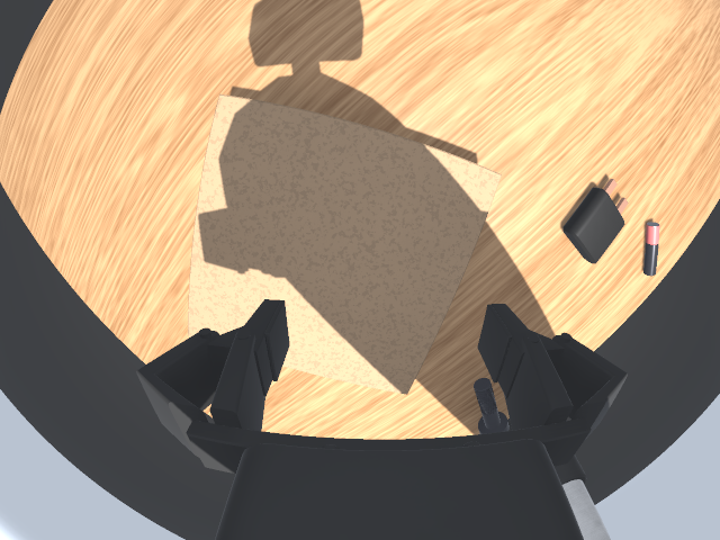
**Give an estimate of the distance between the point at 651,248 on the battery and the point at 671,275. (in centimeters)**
188.5 centimetres

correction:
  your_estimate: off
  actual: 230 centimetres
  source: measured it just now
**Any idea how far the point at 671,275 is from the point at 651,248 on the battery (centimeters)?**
230 centimetres

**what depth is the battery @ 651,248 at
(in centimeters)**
24.7 centimetres

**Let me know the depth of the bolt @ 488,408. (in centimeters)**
30.3 centimetres

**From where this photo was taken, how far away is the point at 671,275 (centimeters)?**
149.9 centimetres

